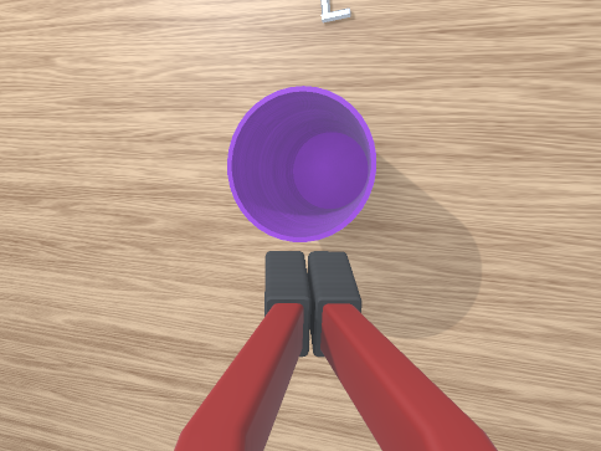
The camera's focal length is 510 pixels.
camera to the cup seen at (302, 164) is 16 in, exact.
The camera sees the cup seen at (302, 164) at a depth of 16 in.
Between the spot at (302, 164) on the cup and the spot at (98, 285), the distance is 9 in.
